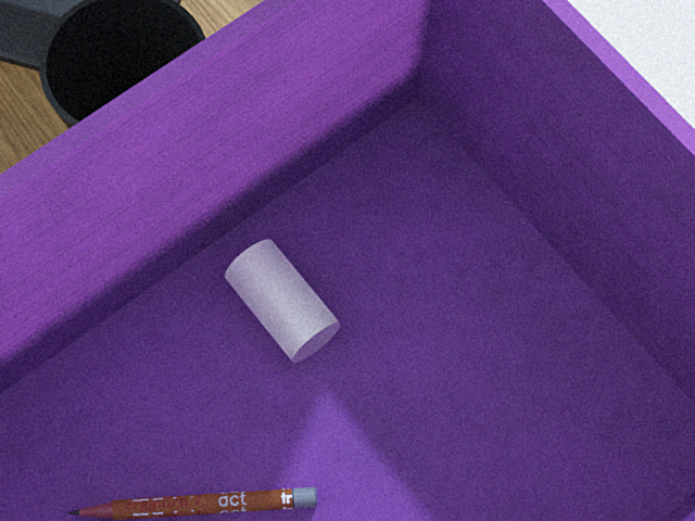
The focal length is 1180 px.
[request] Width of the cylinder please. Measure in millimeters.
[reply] 28
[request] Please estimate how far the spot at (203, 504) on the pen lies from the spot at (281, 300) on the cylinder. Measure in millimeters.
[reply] 102
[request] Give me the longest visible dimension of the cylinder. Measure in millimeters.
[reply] 59
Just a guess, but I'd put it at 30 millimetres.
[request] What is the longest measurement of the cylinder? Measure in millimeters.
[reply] 59
